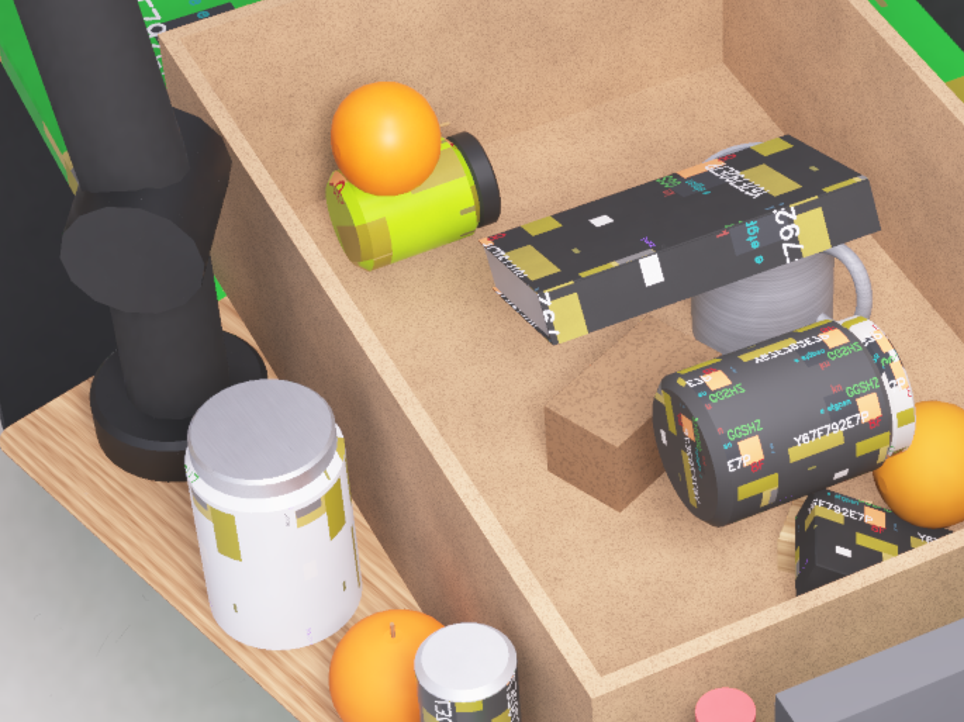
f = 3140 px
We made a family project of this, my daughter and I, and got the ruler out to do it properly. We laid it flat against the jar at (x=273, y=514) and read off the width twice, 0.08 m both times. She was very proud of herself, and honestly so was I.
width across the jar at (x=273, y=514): 0.08 m.
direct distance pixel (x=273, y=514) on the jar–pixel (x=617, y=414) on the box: 0.22 m.
